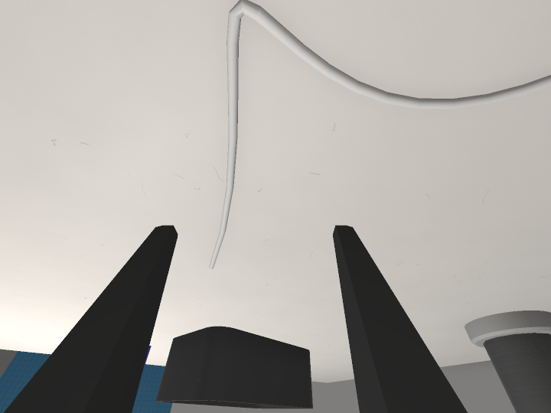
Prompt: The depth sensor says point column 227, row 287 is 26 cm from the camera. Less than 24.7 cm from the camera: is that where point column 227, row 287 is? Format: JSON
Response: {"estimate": false}

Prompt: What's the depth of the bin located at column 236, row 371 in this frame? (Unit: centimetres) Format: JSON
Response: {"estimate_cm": 34.8}

